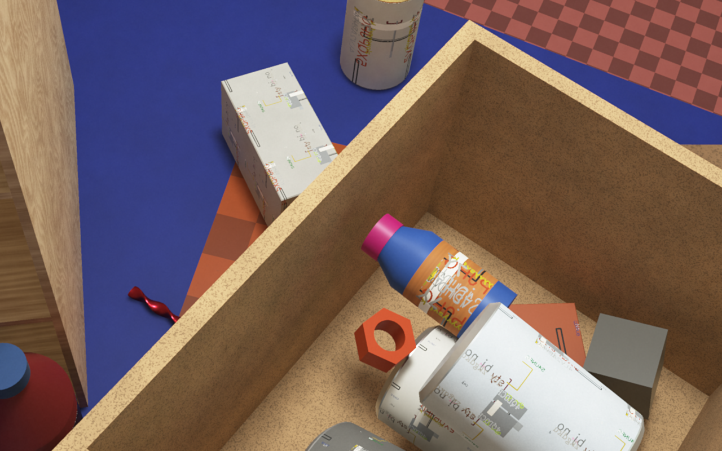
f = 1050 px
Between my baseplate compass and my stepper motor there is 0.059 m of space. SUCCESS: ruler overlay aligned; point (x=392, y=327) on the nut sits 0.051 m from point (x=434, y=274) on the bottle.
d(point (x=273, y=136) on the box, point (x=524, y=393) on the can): 0.43 m
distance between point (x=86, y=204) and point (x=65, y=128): 0.1 m
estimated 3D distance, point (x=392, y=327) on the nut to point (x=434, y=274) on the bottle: 0.051 m
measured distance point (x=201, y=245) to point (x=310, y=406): 0.201 m
